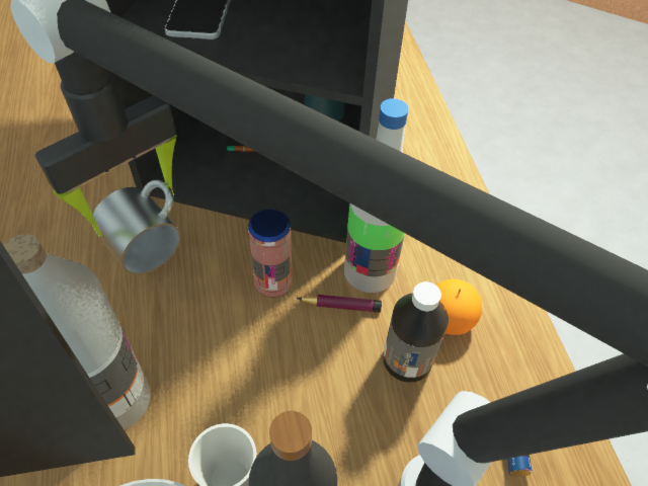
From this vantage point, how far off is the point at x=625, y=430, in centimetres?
35.1 cm.

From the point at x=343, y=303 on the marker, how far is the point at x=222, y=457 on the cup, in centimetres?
It's about 25.4 cm.

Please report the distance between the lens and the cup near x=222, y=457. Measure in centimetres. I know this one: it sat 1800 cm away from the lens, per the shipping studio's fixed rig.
I think there's been a mix-up: it looks like 69.2 cm, not 1800 cm.

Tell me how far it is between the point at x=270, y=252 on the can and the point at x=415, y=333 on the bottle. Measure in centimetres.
About 20.7 cm, straight-line.

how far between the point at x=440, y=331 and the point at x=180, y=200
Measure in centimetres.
Just about 46.8 cm.

